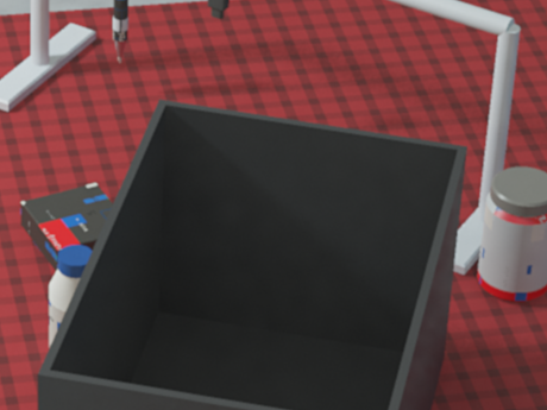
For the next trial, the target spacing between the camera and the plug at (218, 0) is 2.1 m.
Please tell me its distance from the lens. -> 2.57 m
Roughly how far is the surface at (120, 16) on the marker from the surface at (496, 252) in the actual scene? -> 0.46 m
